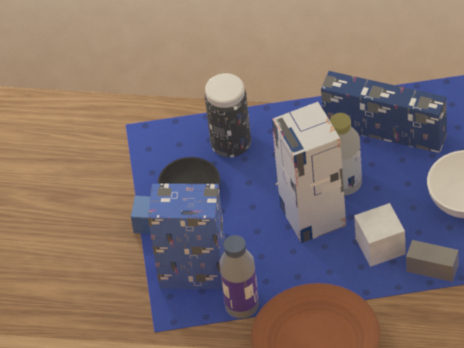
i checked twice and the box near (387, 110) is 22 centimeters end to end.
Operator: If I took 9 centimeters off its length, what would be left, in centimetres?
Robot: 13 centimeters
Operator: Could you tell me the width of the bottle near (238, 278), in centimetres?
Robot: approximately 5 centimeters
